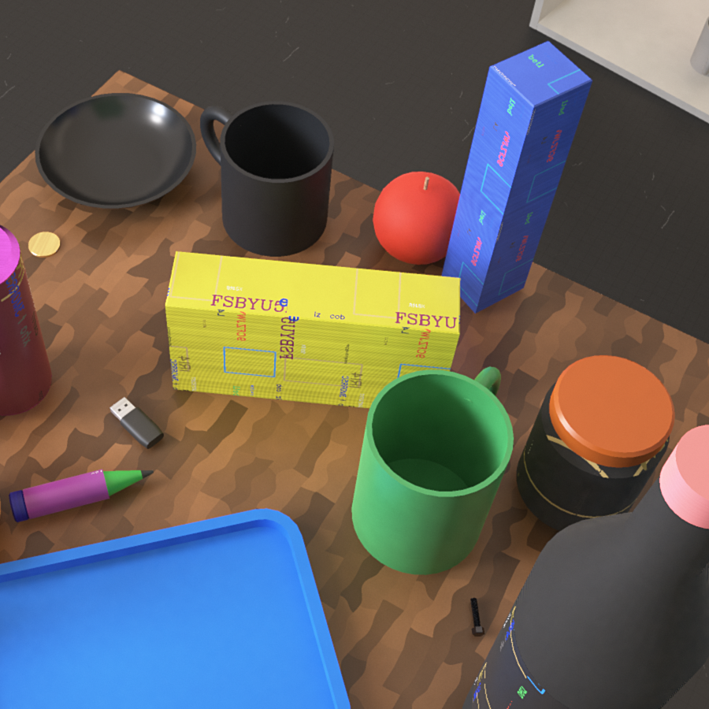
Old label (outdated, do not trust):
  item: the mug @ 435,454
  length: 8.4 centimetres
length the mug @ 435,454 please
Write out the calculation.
Depth ≈ 64.2 cm
Opposite edges: (415, 573), (450, 372)
Size in the image = √((450 − 415)² + (573 − 372)²) = 204 px
Focal length ≈ 1130 px
Actual size = depth × size in the image / focal length = 64.2 × 204 / 1130 = 11.6 cm
